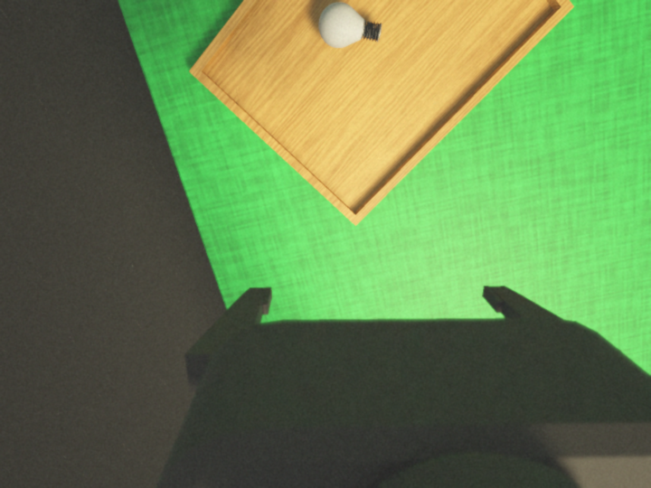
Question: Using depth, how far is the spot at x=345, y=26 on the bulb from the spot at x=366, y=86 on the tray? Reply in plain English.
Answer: That's roughly 5.3 cm.

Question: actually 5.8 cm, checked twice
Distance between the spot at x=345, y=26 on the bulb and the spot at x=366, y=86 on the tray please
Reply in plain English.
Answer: The answer is 5.8 cm.

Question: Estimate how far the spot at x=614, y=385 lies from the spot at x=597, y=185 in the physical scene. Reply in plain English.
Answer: 38.5 cm

